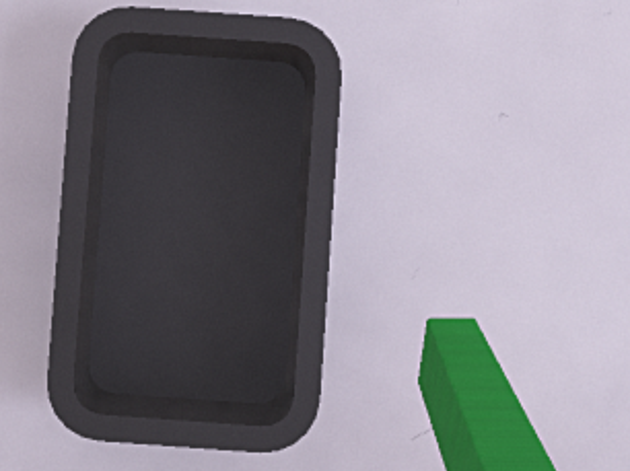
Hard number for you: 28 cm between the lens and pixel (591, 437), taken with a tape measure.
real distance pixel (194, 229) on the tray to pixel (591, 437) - 14.5 cm
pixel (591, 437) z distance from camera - 28 cm
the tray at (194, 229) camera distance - 25.9 cm
